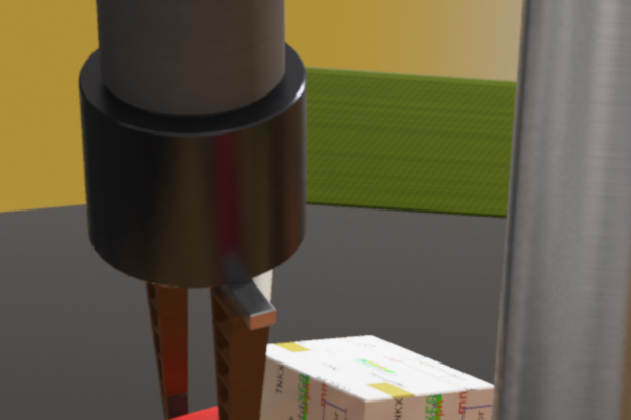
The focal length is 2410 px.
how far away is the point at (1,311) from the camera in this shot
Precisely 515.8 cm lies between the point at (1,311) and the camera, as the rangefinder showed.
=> The camera is 515.8 cm from the point at (1,311).
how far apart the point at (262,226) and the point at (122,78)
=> 6.8 cm
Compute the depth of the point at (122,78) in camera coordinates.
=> The depth is 76.5 cm.
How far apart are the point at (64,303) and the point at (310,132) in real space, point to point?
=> It comes to 249.9 cm.
